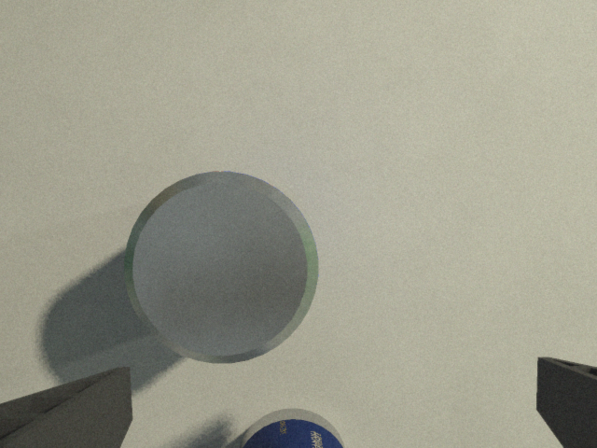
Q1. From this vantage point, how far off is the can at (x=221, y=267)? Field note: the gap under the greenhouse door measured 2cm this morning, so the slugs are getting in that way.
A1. 18cm.

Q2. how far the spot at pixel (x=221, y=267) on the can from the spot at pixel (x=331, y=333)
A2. 14cm.

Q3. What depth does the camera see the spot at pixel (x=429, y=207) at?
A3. 30cm.

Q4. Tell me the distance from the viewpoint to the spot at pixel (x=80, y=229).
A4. 30cm.

